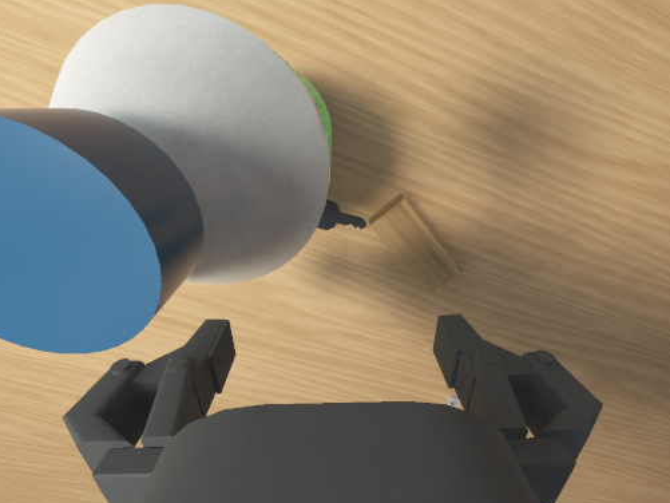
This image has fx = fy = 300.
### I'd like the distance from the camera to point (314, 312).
23.2 cm

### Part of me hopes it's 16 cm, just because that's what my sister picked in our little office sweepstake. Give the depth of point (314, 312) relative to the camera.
23.2 cm

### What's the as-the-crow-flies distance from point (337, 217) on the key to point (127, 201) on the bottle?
16.6 cm

